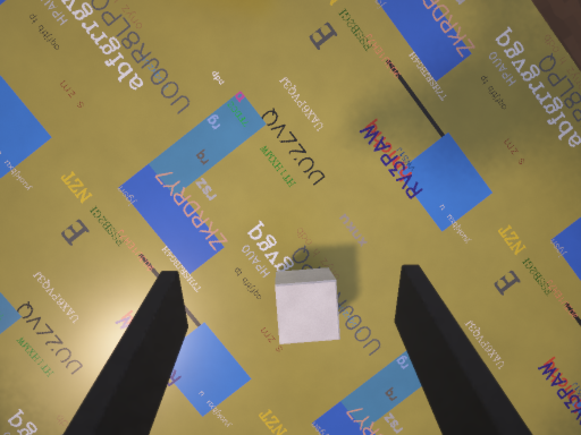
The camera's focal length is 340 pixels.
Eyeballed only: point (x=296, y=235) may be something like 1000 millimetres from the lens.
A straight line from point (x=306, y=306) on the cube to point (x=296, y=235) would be 66 millimetres long.
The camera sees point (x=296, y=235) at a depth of 291 millimetres.
